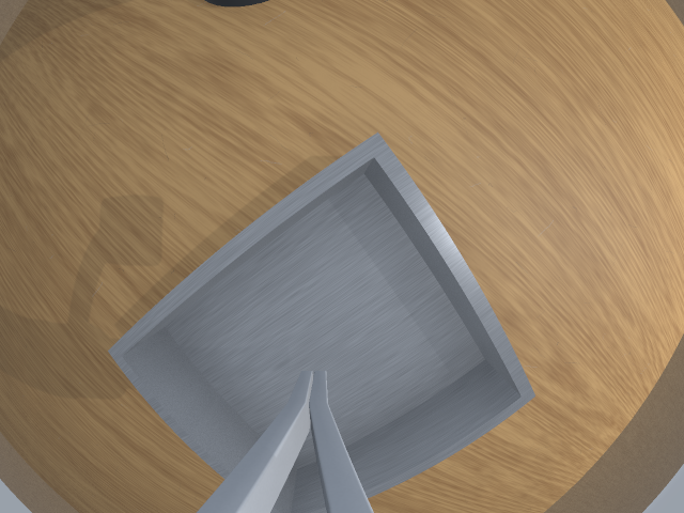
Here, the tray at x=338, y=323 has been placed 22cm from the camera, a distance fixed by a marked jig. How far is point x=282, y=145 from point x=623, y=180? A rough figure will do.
Approximately 32cm.

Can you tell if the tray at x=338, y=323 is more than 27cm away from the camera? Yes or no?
No.

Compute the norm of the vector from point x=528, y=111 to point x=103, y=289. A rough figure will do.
Approximately 40cm.

